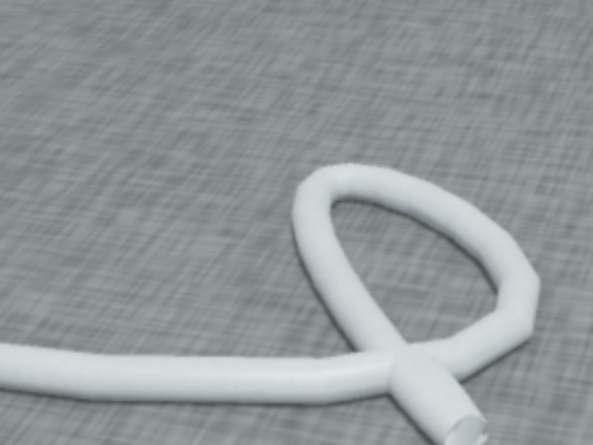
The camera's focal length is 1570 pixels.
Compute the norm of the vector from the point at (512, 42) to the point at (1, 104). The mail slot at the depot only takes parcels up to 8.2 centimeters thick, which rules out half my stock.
Straight line: 11.3 centimeters.
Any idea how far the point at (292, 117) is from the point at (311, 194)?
About 4.8 centimeters.
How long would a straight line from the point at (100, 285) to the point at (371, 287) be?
About 4.6 centimeters, straight-line.
